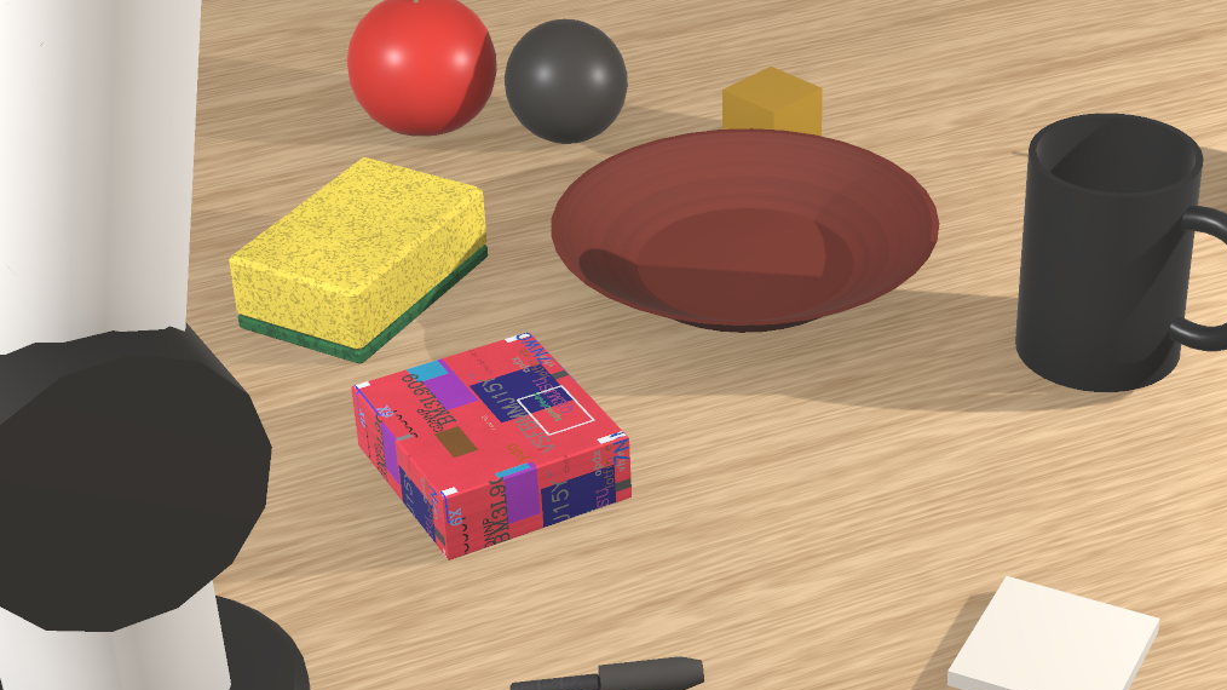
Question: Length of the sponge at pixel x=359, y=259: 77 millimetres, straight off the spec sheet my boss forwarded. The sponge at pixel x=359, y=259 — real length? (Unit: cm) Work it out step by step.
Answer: Real size = 7.7 cm, as given
There's nothing to calculate: the length is 7.7 cm.
